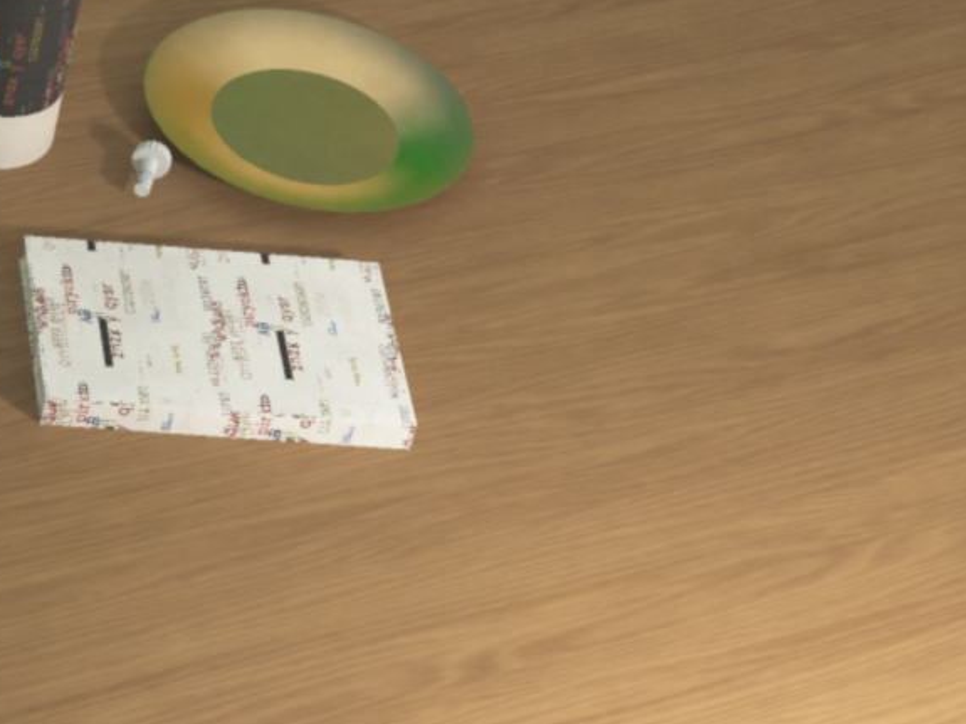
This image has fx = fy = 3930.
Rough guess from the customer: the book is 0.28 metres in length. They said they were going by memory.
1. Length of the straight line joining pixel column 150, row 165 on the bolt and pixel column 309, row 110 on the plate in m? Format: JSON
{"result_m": 0.15}
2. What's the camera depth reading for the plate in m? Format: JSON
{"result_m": 2.52}
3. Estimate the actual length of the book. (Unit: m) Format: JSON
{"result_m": 0.22}
